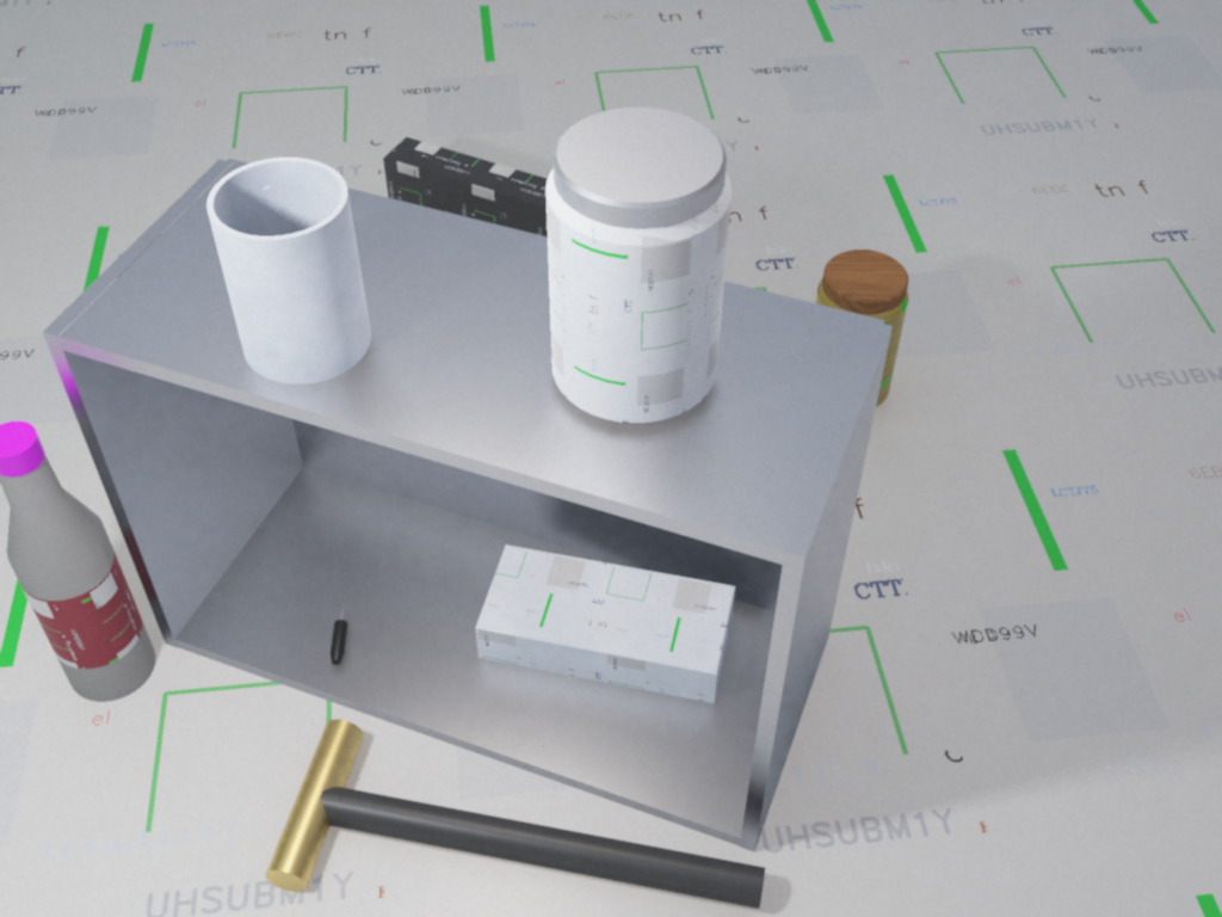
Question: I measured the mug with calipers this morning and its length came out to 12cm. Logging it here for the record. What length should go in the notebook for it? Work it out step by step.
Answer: True size ≈ 12.0 cm (as stated)
So the length is 12.0 cm.
